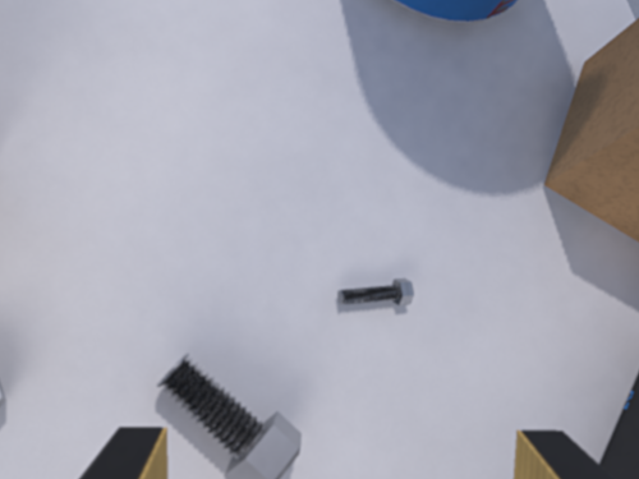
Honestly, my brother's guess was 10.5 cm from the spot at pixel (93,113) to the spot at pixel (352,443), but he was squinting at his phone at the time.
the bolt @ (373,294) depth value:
17 cm.
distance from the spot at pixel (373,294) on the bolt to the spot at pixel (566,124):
9.1 cm.
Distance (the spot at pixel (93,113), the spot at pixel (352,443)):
10.3 cm.
